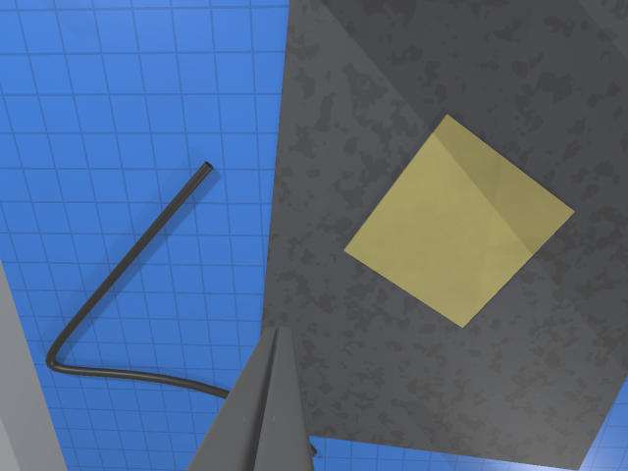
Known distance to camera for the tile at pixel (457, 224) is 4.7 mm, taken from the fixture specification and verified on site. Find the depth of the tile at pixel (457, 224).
Roughly 217 mm. The 4.7 mm figure must have the wrong number or unit.
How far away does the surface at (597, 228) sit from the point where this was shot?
217 mm or so.
